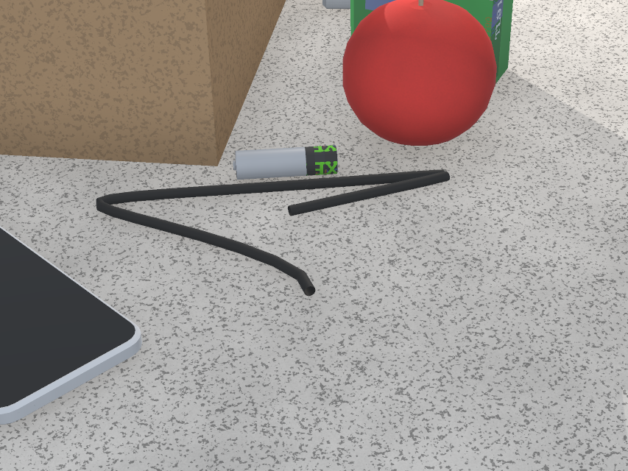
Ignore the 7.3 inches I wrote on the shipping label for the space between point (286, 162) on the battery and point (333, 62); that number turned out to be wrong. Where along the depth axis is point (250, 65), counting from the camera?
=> 26.1 inches
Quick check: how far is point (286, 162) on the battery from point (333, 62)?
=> 5.4 inches
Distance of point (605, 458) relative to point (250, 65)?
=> 13.2 inches
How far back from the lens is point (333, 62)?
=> 27.1 inches
